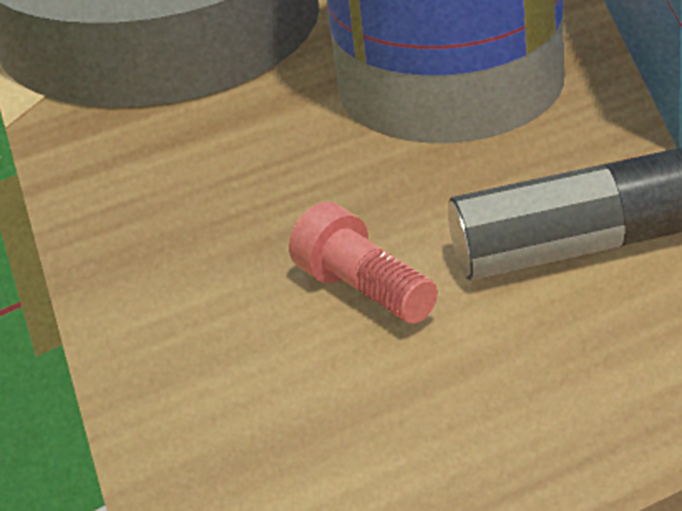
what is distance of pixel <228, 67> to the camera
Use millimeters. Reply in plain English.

Pixel <228, 67> is at a depth of 336 mm.

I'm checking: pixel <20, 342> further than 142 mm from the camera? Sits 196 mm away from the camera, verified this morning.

yes

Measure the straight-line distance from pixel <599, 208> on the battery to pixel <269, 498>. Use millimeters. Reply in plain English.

From pixel <599, 208> on the battery to pixel <269, 498> it is 74 mm.

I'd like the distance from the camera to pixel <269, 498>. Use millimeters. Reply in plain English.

Pixel <269, 498> sits 247 mm from the camera.

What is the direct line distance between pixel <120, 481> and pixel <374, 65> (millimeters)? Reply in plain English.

Between pixel <120, 481> and pixel <374, 65>, the distance is 98 mm.

